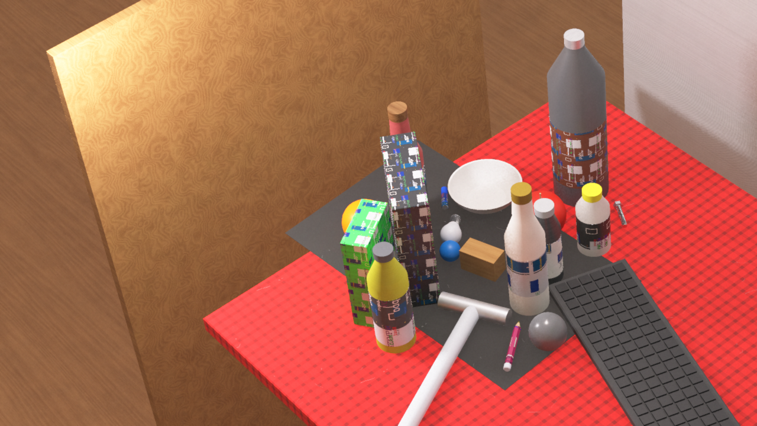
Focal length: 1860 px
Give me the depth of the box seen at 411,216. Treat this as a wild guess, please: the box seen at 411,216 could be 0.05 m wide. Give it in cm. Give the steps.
Physical size ~ 5.6 cm
Edge pixels: (392, 222), (430, 217)
Size in pixels = sqrt((430 - 392)**2 + (222 - 217)**2) = 38 px
Depth = focal length * physical size / size in pixels = 1860 * 5.6 / 38 = 274.1 cm
